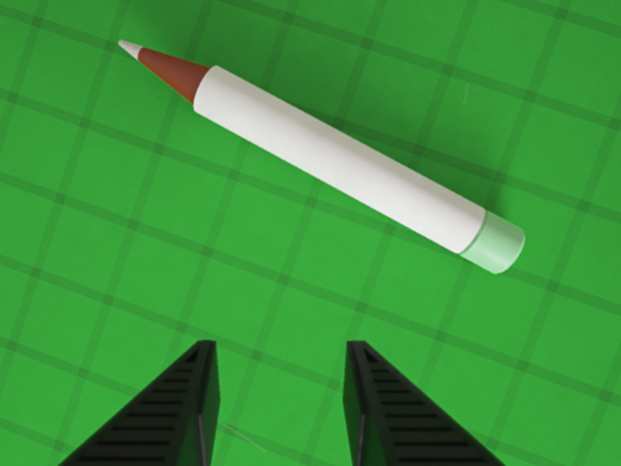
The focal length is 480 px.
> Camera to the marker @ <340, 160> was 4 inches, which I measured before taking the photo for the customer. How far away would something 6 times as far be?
24 inches.
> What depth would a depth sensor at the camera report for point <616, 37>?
4.4 inches.
